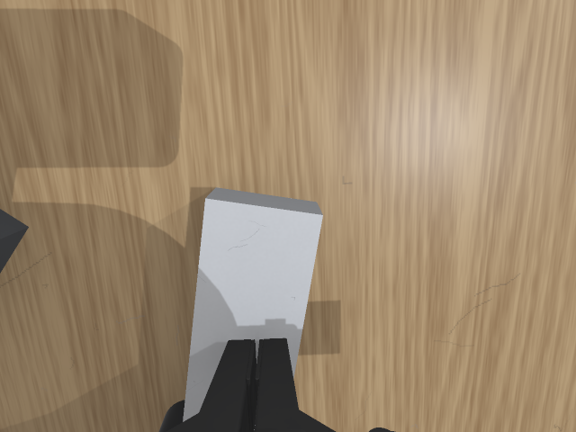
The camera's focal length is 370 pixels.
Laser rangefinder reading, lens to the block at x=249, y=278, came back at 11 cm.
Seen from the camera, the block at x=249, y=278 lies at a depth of 11 cm.
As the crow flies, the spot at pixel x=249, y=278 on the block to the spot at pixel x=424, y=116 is 7 cm.
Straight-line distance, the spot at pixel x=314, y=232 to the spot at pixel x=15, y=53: 10 cm.
